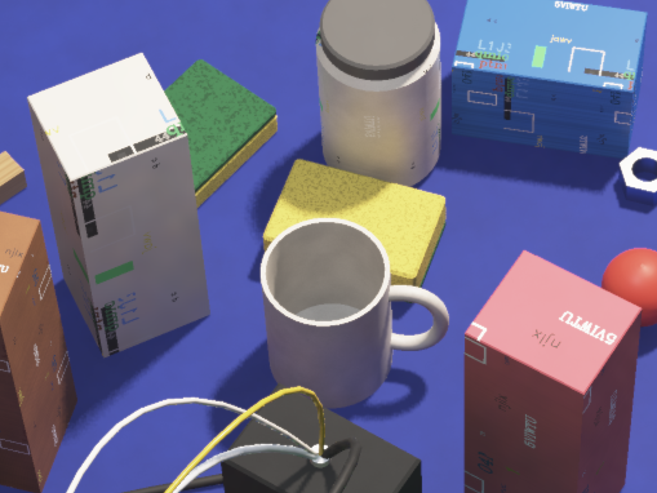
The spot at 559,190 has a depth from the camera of 1.93 m.
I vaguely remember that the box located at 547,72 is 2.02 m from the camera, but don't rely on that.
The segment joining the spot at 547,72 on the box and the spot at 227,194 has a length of 0.23 m.
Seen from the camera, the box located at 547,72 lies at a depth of 1.88 m.
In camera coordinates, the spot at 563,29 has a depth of 1.9 m.
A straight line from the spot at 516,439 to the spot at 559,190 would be 0.29 m long.
